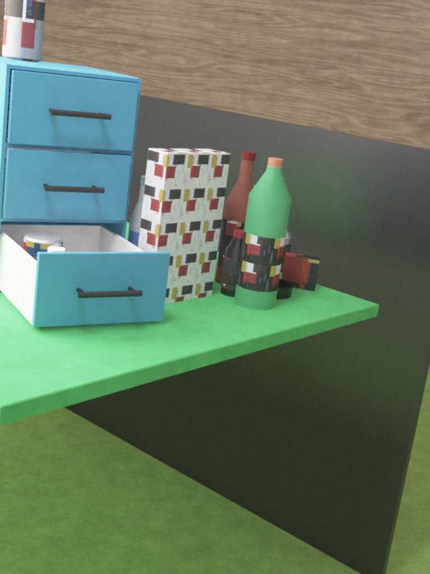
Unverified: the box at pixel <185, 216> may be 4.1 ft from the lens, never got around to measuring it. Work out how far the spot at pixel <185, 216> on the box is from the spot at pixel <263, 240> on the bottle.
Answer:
0.6 ft
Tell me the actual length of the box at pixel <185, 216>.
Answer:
1 ft
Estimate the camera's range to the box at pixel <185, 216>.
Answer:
5.5 ft
